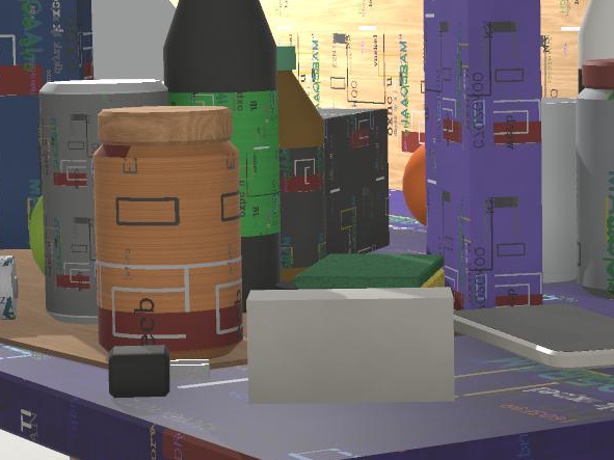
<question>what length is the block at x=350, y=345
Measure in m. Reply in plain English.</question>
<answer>Probably 0.084 meters.</answer>
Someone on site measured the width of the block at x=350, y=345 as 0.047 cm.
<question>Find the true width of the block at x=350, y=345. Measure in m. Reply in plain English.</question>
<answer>0.047 cm can't be right. It looks like about 0.047 meters.</answer>
